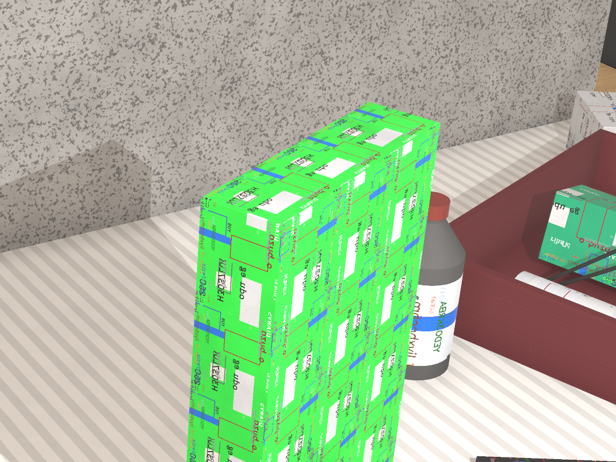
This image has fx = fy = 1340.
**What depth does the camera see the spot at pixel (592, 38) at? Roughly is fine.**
Roughly 68 inches

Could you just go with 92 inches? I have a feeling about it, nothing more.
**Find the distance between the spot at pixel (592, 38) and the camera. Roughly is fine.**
Roughly 68 inches

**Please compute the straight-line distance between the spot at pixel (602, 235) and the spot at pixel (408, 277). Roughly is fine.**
Roughly 18 inches

